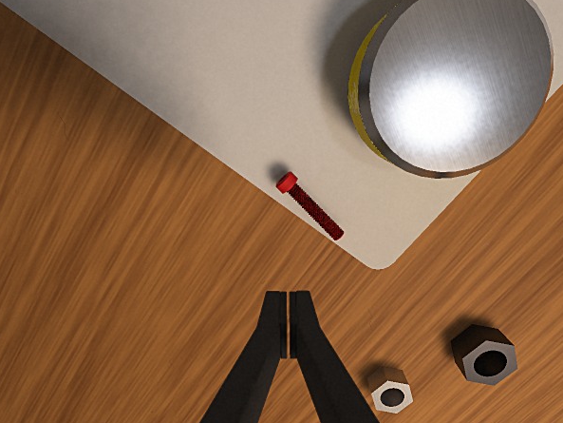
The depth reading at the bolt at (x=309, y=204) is 7.6 inches.
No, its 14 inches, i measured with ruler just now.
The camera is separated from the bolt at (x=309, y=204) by 14 inches.
